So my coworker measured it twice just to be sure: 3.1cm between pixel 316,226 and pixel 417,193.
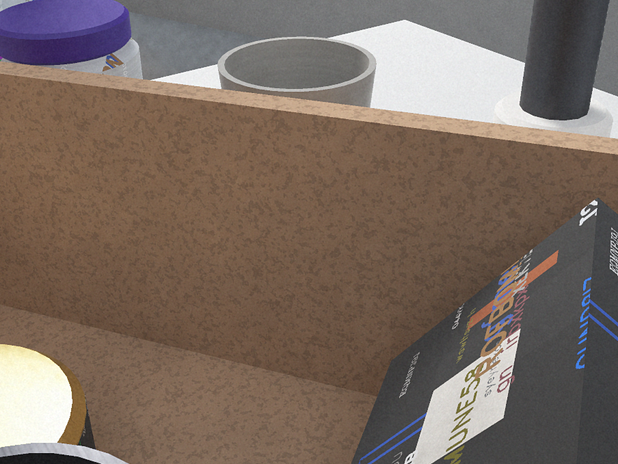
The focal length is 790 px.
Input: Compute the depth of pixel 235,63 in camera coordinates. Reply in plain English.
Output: The camera is 27.5cm from pixel 235,63.
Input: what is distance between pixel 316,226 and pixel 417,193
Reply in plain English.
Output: It comes to 3.1cm.
